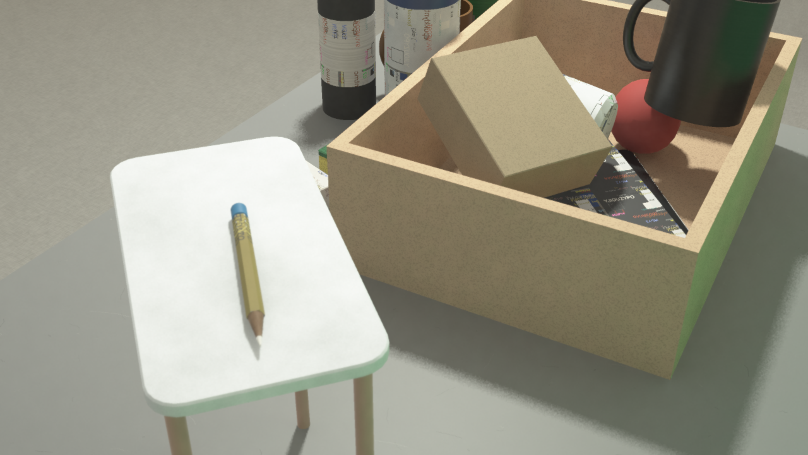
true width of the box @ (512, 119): 11.7 cm
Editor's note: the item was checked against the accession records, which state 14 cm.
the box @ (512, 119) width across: 14 cm
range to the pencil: 56 cm
